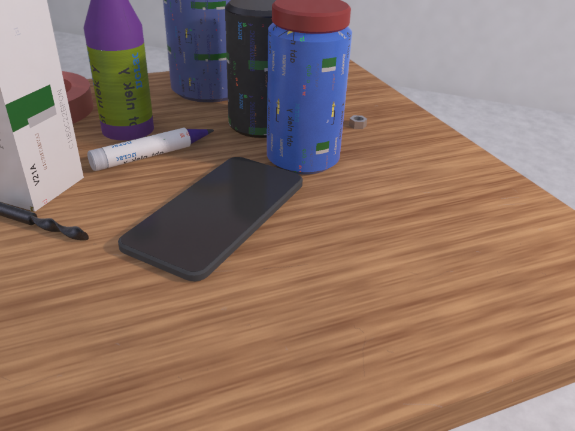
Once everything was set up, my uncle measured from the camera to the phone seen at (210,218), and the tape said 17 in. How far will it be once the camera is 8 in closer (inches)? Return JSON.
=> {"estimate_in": 9}
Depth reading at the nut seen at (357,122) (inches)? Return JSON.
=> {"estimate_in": 23.5}
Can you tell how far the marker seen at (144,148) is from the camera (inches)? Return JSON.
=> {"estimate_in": 20.3}
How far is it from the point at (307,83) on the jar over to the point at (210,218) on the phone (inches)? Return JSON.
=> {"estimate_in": 5.6}
